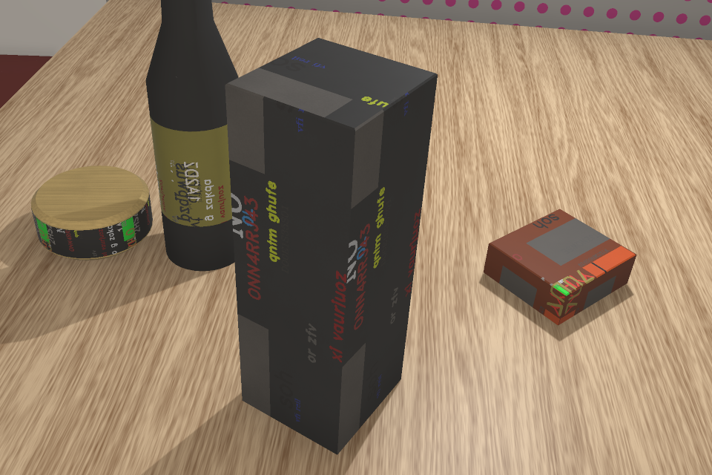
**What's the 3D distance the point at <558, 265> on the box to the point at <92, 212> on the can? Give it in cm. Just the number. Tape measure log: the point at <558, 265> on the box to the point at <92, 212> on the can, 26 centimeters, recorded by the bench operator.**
26

